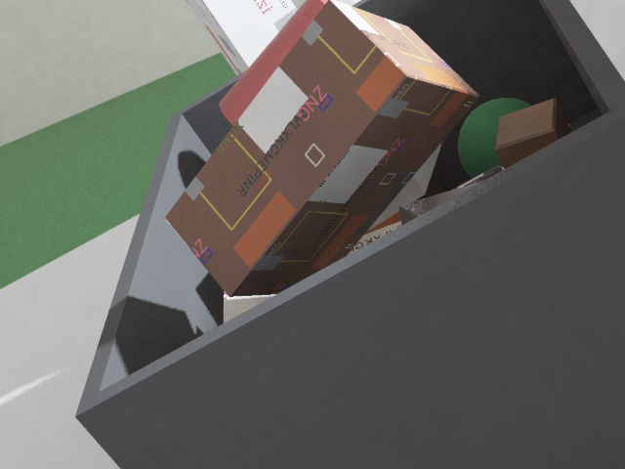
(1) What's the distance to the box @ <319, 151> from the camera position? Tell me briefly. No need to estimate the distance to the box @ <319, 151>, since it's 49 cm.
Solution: The depth is 49 cm.
